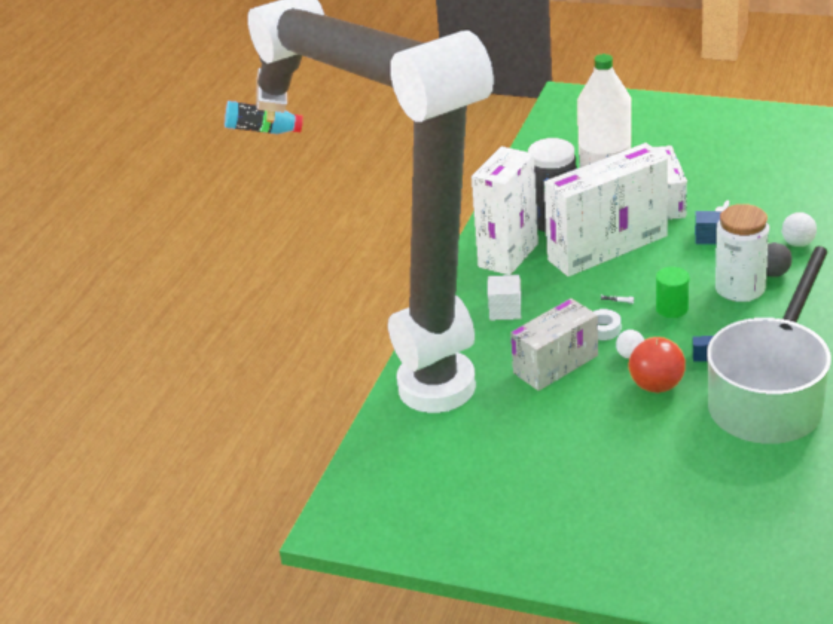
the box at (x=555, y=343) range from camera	2.16 m
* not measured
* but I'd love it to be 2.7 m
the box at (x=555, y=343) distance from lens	2.16 m
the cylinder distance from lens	2.27 m
